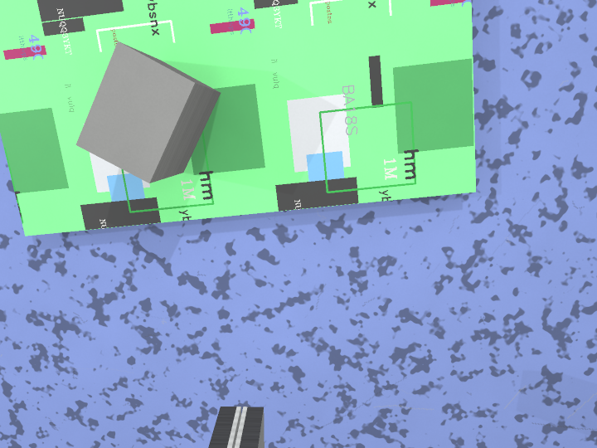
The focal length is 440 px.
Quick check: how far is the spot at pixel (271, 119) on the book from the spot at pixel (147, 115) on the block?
Around 6 cm, point to point.
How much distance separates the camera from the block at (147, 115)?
Estimated at 16.2 cm.
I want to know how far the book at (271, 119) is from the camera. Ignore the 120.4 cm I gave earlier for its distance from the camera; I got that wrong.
Roughly 20.2 cm.
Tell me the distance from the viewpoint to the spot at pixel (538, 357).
Estimated at 23.4 cm.
